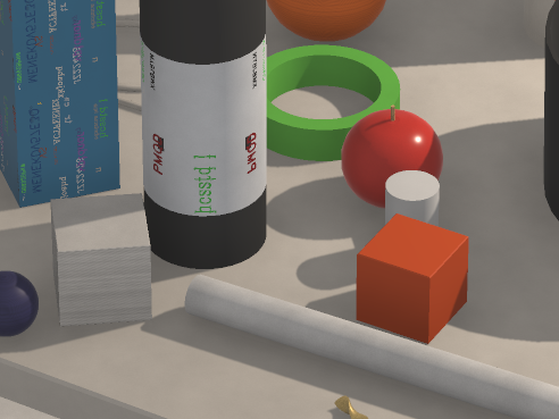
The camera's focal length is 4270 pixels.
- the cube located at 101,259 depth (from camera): 2.55m
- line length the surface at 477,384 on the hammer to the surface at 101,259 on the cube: 0.24m
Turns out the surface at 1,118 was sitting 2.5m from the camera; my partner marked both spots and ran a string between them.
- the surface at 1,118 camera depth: 2.5m
